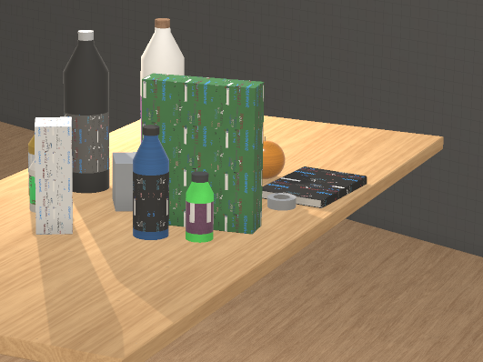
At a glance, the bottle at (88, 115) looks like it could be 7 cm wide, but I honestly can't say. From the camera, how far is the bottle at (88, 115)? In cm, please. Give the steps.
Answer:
Physical size ≈ 8.6 cm
Opposite edges: (64, 111), (108, 111)
Size in pixels = 108 - 64 = 44 px
Focal length ≈ 1630 px
Distance = focal length × physical size / size in pixels = 1630 × 8.6 / 44 = 318.6 cm
